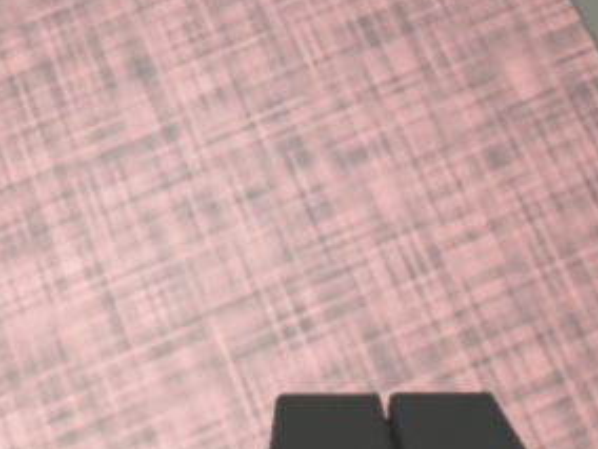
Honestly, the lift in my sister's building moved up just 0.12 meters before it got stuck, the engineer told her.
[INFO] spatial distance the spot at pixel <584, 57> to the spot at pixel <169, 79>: 0.15 meters
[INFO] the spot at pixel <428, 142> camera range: 0.32 meters
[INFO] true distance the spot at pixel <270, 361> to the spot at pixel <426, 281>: 0.06 meters
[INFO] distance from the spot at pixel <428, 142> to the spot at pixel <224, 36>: 0.08 meters
